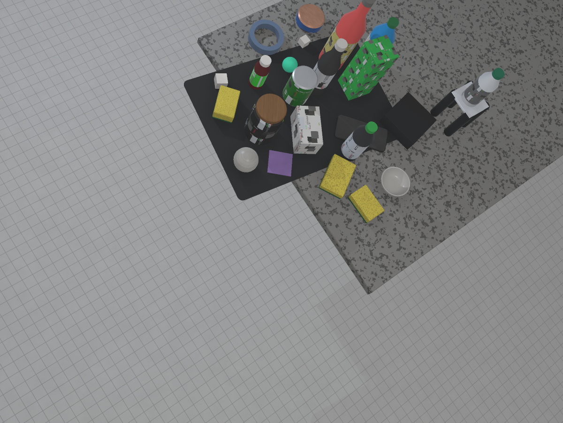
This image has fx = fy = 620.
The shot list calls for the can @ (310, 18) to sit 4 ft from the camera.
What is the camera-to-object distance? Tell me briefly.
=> 6.1 ft, roughly.
